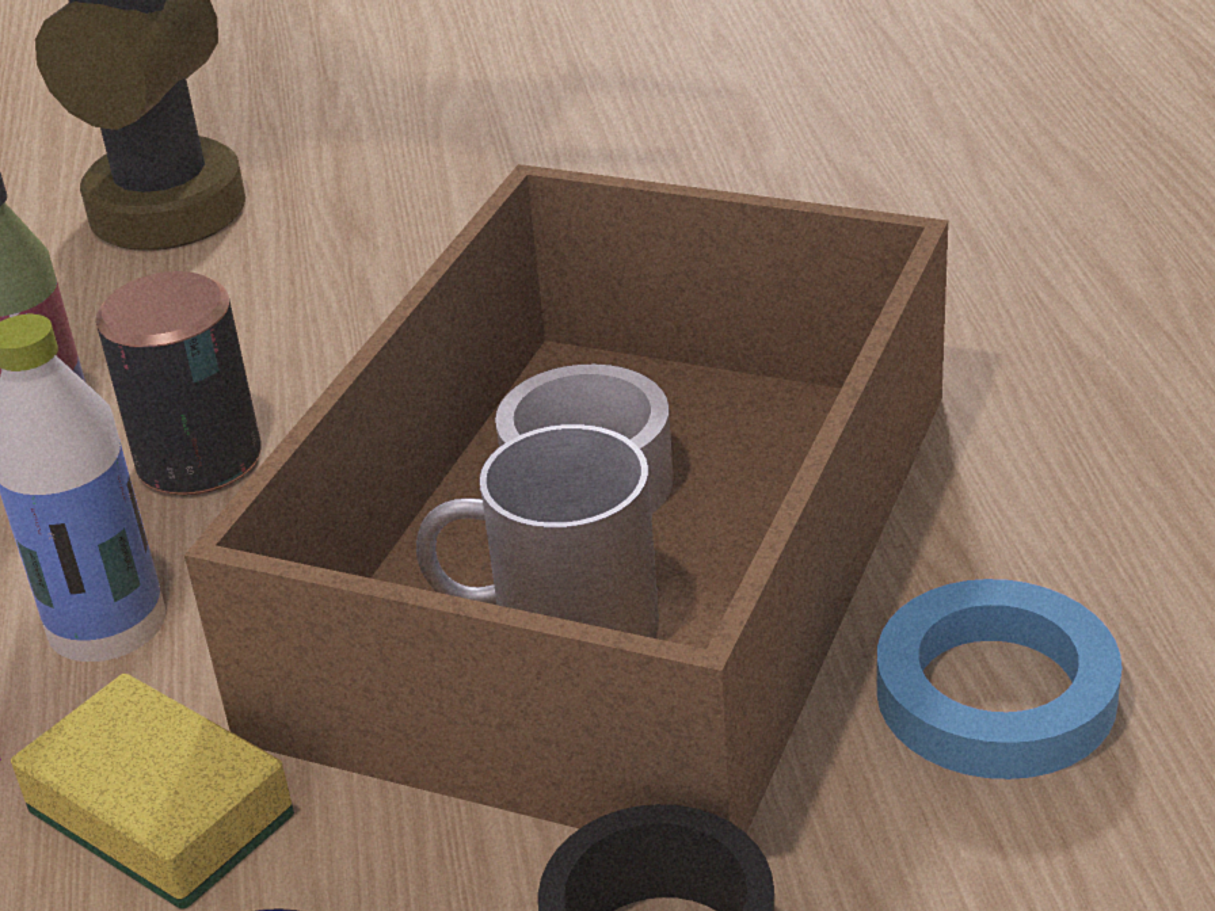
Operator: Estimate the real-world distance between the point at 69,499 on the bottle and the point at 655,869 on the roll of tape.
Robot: 343 mm
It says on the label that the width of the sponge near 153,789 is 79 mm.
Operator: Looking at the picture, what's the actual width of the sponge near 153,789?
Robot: 79 mm
